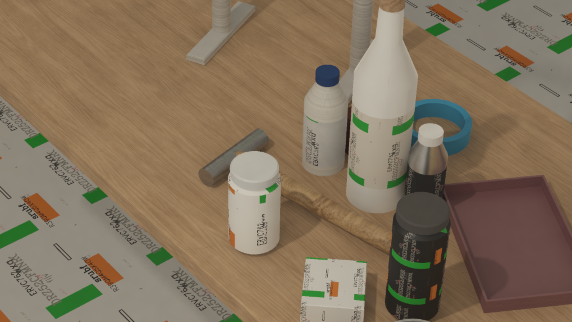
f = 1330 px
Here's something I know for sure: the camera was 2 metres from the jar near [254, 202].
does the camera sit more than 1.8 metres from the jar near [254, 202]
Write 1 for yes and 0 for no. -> 1
